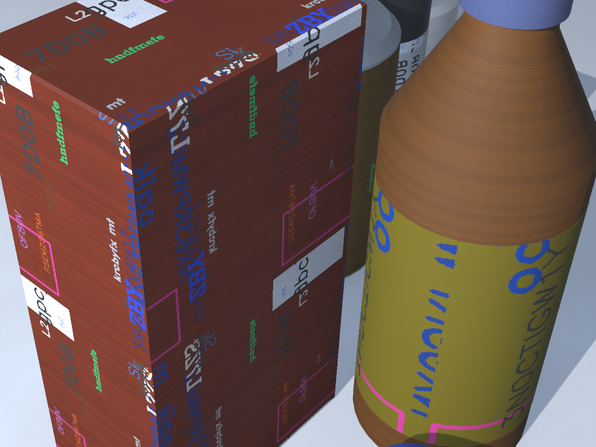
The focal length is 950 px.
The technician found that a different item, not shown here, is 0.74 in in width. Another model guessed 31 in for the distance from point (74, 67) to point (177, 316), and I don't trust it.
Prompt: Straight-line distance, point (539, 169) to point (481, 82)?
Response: Around 1 in.

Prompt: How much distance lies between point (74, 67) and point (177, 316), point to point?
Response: ~3 in

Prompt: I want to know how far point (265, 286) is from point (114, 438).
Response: Somewhere around 3 in.

